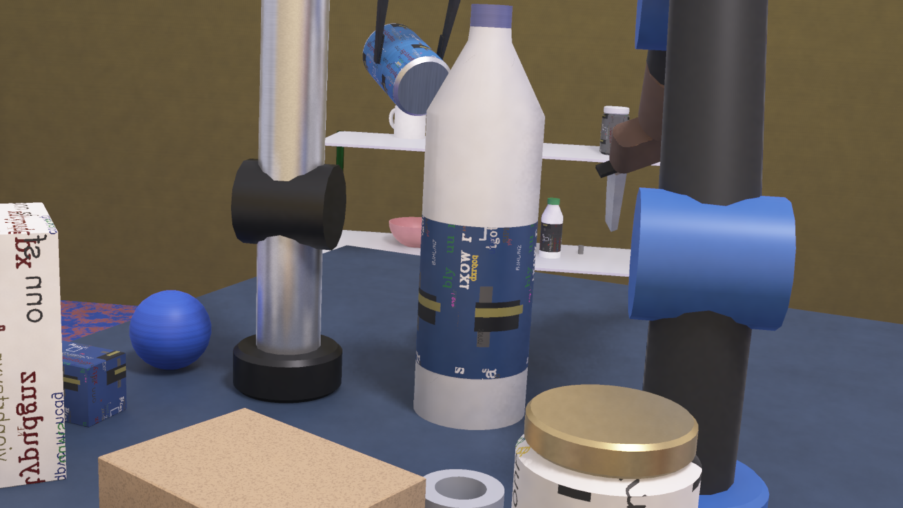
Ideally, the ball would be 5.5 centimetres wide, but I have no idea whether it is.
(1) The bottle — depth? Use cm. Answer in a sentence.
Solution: The camera depth at the bottle is 72.5 centimetres.
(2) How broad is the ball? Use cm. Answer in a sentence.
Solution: Edge to edge, the ball spans 6.5 centimetres.
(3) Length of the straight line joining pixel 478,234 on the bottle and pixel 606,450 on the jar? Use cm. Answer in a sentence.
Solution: Between pixel 478,234 on the bottle and pixel 606,450 on the jar, the distance is 33.6 centimetres.
